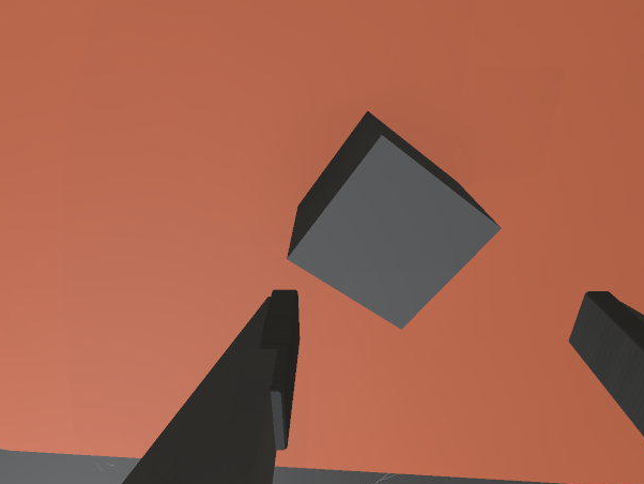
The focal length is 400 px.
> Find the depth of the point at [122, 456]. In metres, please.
0.295 m
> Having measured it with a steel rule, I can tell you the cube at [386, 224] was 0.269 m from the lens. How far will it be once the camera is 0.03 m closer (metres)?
0.239 m
